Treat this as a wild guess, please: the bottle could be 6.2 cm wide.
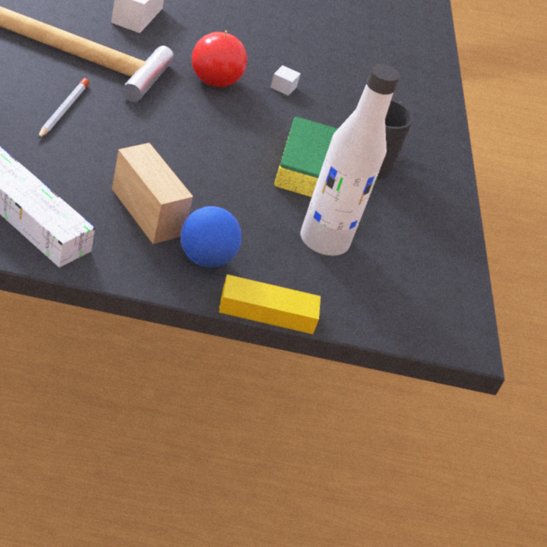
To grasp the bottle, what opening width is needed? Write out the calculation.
Depth: about 112.0 cm
Endpoints: (328, 150), (380, 168)
Apparent size = sqrt((380 - 328)^2 + (168 - 150)^2) = 55 px
Focal length: about 1040 px
Real size = depth * apparent size / focal length = 112.0 * 55 / 1040 = 5.9 cm
